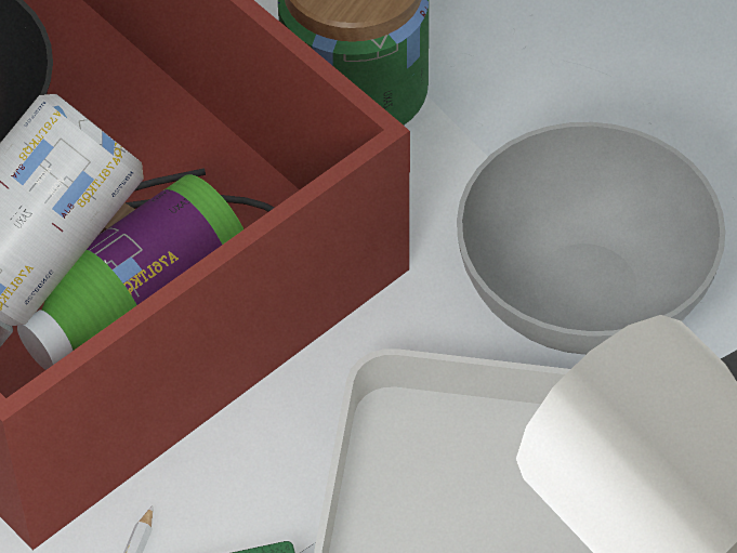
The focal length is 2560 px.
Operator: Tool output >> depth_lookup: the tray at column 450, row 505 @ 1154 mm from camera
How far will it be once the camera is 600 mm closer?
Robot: That would be 554 mm.
